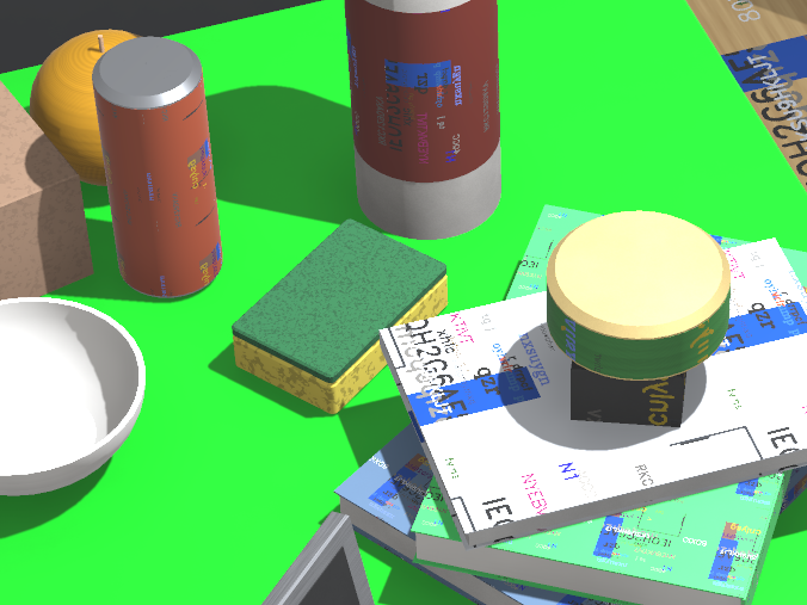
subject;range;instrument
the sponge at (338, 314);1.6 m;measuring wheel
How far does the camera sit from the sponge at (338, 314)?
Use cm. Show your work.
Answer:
Distance from the camera ≈ 160.0 cm (your figure)
So the depth is 160.0 cm.
